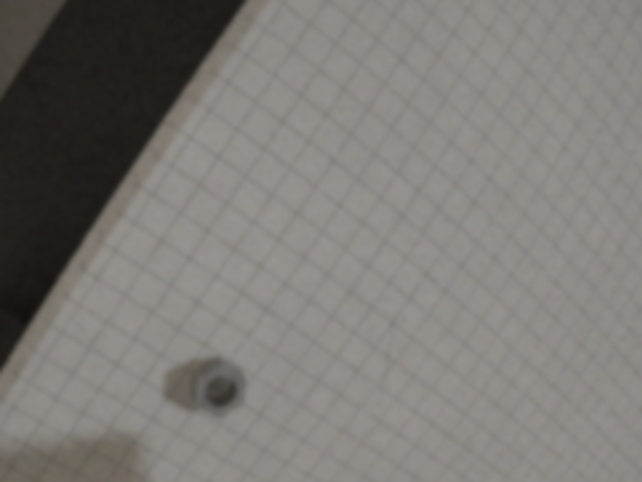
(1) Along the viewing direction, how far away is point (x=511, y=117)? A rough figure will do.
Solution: 18 cm.
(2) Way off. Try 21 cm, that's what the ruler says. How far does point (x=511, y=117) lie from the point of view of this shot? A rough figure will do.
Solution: 21 cm.
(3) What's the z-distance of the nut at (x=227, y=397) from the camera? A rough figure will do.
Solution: 19 cm.
